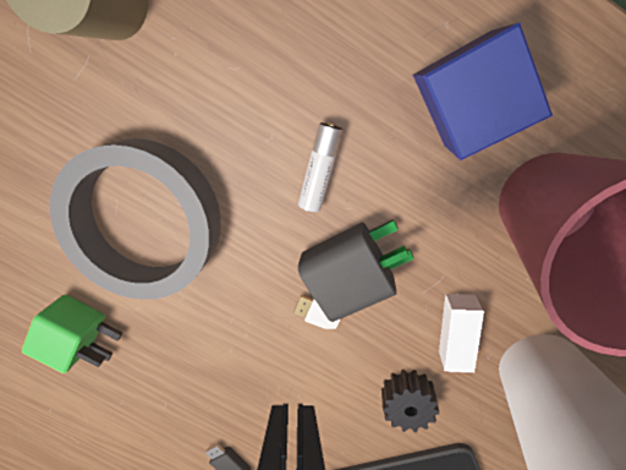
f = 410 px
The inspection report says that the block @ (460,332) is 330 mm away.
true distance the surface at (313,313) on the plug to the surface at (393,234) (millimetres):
97
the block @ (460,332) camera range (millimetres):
330
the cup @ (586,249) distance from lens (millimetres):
293
